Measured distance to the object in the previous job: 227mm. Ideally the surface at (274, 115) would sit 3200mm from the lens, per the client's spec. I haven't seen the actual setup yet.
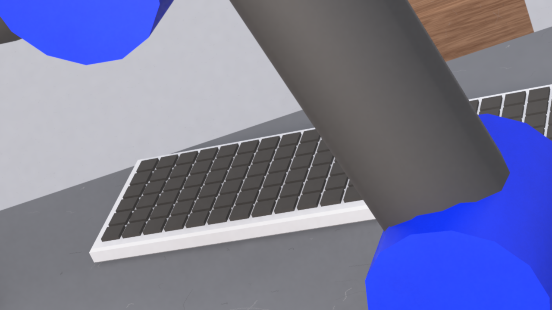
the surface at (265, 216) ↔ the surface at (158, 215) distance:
101mm
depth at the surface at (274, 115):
2953mm
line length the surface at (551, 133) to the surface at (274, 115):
1887mm
